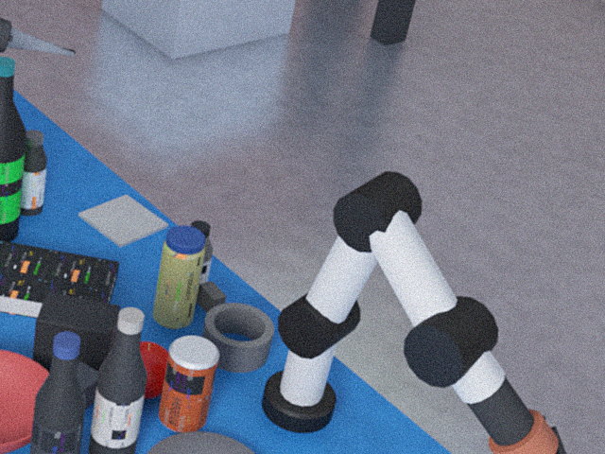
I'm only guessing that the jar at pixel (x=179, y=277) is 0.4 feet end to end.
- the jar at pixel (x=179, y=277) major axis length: 0.5 feet
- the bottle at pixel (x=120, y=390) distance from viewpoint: 4.9 feet
